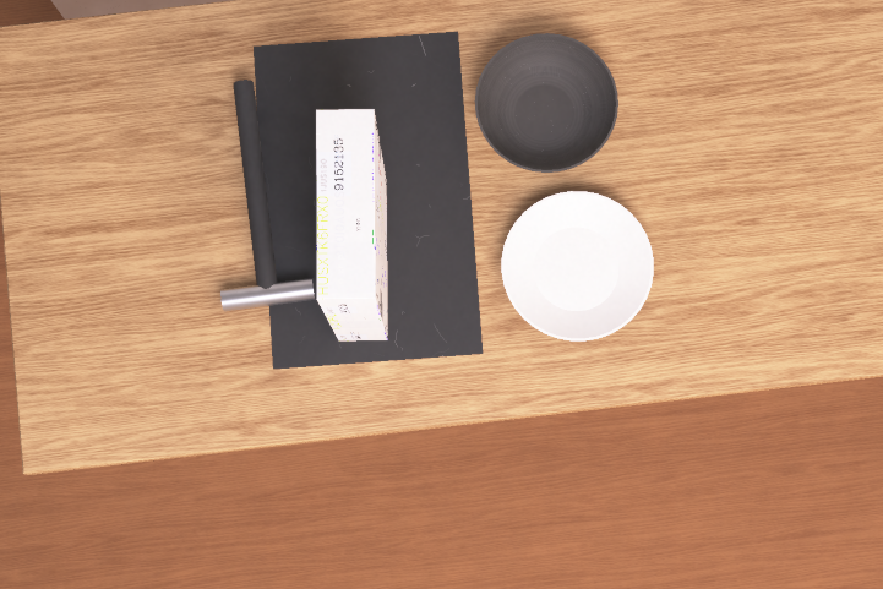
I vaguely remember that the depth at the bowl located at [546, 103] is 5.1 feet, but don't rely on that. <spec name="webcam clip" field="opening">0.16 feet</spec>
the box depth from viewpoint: 4.9 feet
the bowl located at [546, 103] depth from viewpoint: 5.9 feet
